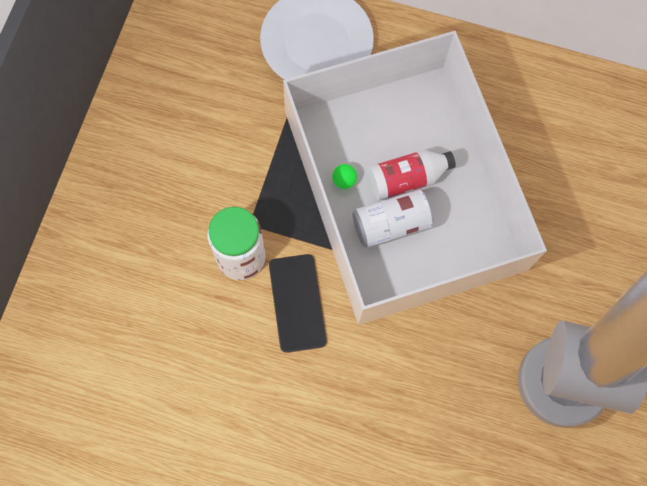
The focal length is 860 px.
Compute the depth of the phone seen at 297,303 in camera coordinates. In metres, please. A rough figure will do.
1.4 m
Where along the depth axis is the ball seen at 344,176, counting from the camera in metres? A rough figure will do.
1.4 m
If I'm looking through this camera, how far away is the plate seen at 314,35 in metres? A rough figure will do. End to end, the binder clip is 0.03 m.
1.6 m
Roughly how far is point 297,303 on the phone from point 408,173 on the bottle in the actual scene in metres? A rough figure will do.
0.3 m
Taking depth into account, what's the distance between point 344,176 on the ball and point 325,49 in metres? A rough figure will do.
0.3 m
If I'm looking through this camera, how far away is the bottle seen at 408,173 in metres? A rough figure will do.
1.4 m
